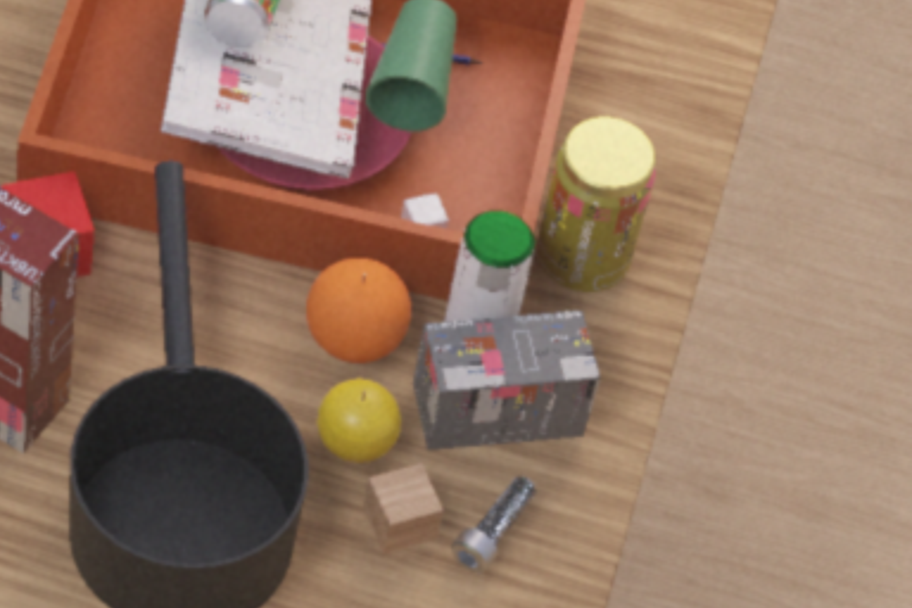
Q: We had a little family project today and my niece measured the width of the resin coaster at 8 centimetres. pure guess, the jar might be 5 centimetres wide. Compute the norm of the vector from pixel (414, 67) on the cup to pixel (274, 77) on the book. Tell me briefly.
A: About 11 centimetres apart.
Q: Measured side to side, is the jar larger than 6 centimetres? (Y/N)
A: Y
